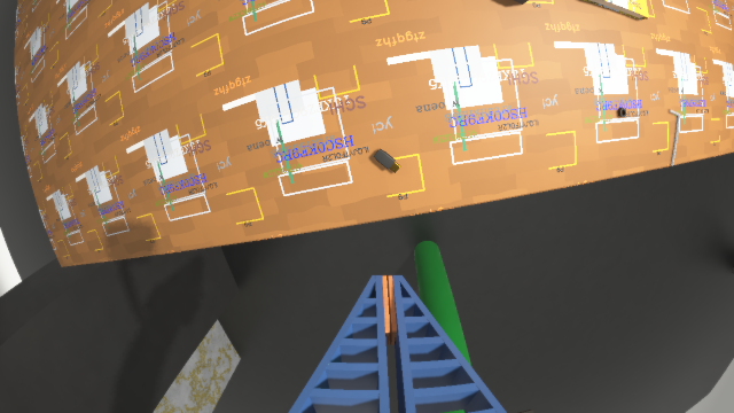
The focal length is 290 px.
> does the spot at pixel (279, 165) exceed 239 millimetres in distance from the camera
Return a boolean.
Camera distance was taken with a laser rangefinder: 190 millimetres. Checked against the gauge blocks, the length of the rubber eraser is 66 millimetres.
false
